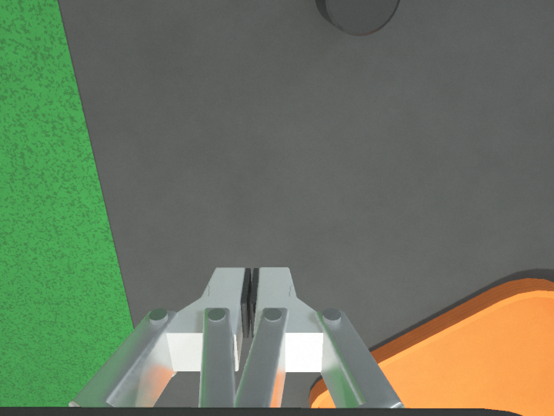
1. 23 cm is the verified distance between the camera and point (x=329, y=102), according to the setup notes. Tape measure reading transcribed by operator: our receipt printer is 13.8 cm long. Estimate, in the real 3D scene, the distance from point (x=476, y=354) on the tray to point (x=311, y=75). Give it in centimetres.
28.5 centimeters
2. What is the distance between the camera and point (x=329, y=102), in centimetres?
23 centimeters
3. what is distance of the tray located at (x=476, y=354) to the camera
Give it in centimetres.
34 centimeters
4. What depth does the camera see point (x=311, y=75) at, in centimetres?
22.2 centimeters
